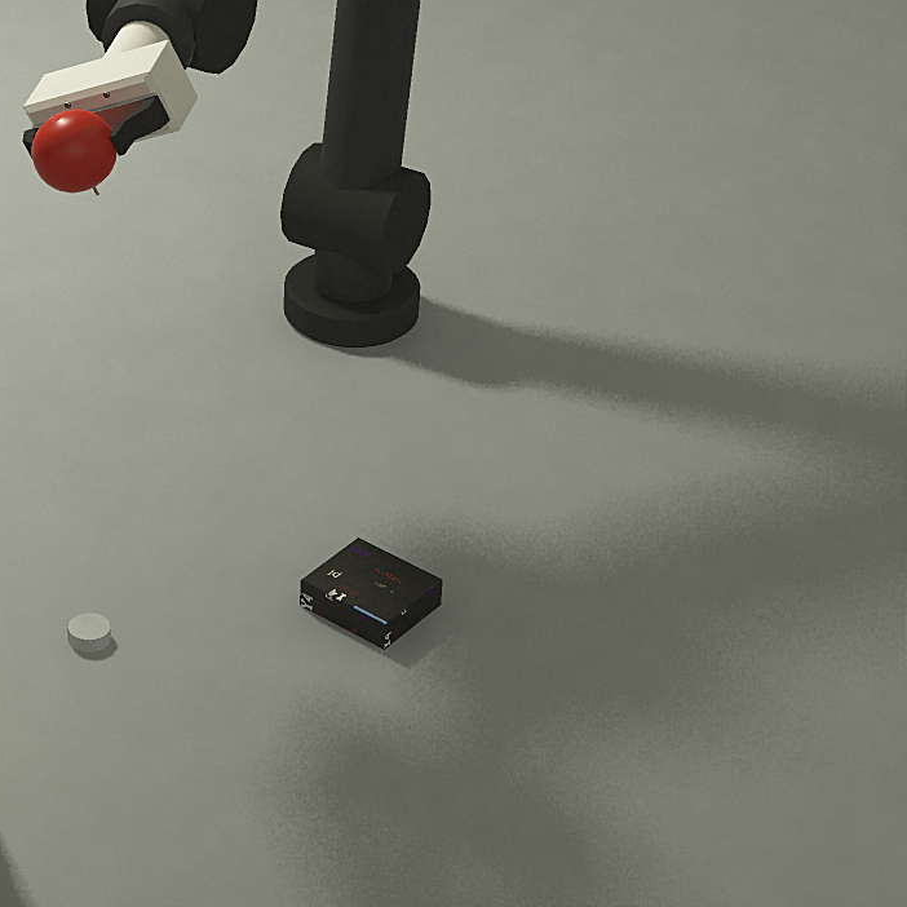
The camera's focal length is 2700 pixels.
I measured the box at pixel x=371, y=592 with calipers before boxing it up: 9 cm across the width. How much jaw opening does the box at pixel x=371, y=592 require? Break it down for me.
Physical span = 9.0 cm (given)
No estimate is needed, so the answer is 9.0 cm.
